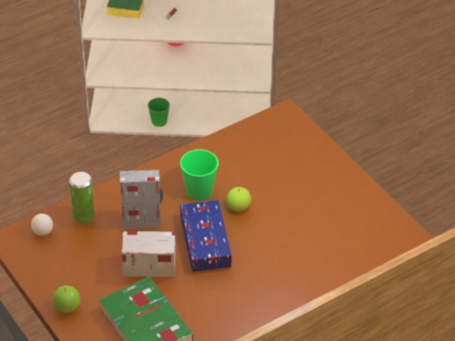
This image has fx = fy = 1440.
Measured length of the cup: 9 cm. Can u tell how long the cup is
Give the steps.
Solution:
Physical size = 9.0 cm (as stated)
There's nothing to calculate: the length is 9.0 cm.
